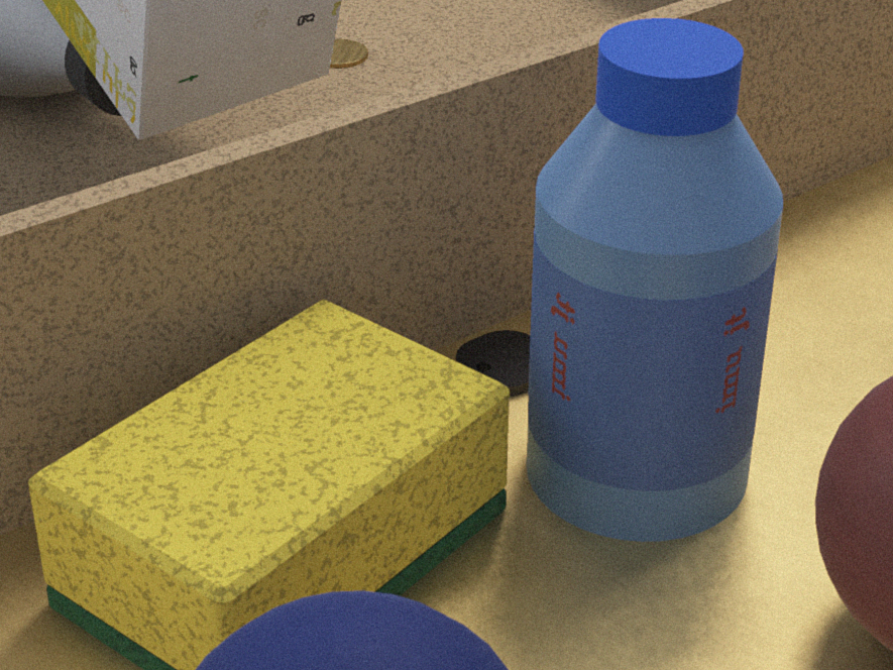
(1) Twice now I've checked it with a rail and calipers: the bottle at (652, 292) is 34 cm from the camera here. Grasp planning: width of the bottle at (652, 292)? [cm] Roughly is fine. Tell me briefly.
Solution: The bottle at (652, 292) has a width of 5 cm.
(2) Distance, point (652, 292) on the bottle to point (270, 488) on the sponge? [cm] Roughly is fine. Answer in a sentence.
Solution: The distance from point (652, 292) on the bottle to point (270, 488) on the sponge is 9 cm.
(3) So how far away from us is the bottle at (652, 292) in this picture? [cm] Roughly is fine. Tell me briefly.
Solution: The camera depth at the bottle at (652, 292) is 34 cm.
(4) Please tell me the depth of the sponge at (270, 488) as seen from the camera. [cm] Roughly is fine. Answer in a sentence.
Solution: The sponge at (270, 488) has a depth from the camera of 33 cm.
